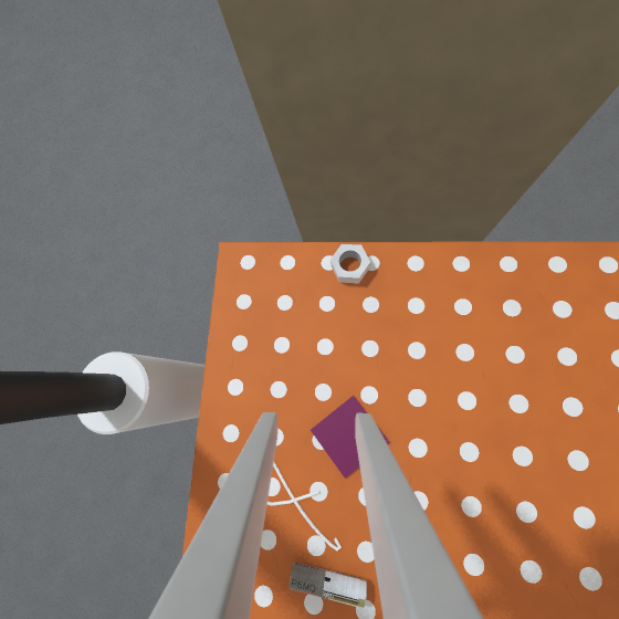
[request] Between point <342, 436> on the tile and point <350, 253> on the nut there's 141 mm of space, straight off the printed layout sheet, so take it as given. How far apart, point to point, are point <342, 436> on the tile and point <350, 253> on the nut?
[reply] 141 mm.
